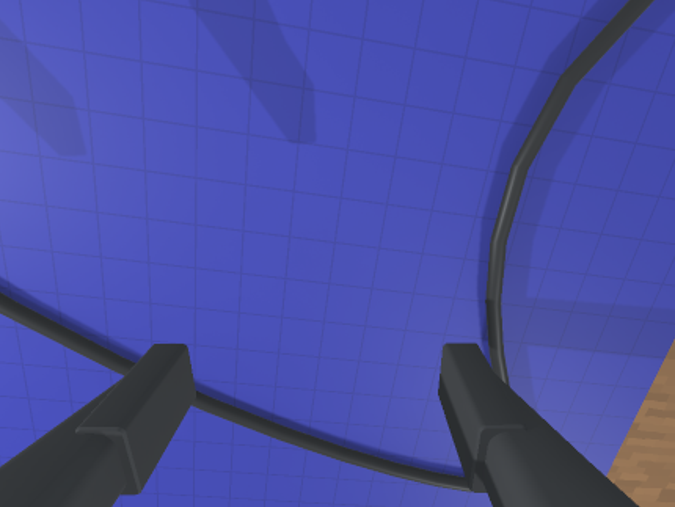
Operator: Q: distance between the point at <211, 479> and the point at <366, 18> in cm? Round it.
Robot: 23 cm.
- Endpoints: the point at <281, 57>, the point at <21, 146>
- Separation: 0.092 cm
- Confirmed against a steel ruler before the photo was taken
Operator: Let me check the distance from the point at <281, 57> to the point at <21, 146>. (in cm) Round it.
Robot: I think there's been a mix-up: it looks like 10 cm, not 0.092 cm.
